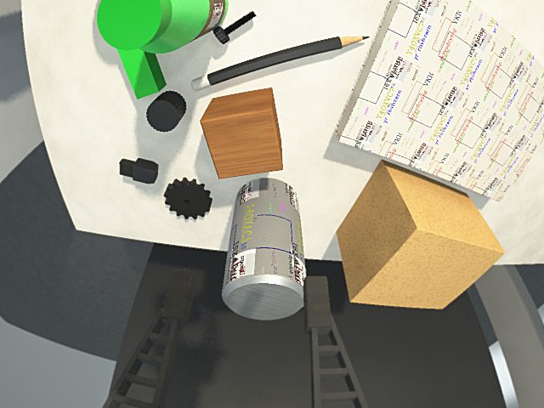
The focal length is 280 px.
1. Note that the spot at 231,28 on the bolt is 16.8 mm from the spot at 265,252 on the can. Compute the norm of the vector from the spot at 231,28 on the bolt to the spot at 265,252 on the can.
16.8 mm can't be right. It looks like about 16.8 centimetres.
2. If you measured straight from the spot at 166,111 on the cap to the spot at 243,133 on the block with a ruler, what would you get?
7.1 centimetres
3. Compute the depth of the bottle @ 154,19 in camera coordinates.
8.7 centimetres
